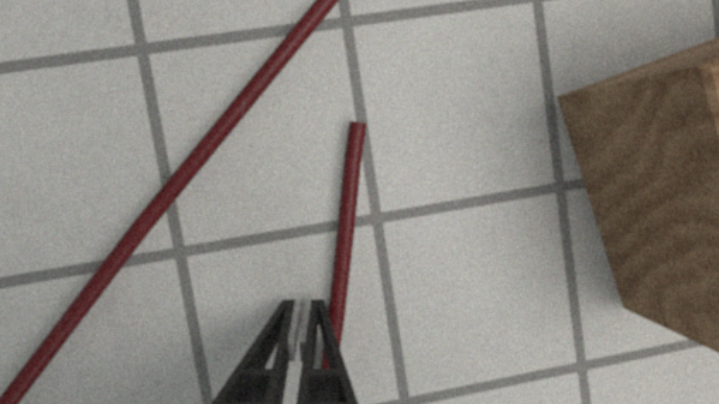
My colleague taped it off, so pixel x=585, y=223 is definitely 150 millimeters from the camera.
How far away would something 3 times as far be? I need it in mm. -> 450
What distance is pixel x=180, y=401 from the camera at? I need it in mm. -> 140
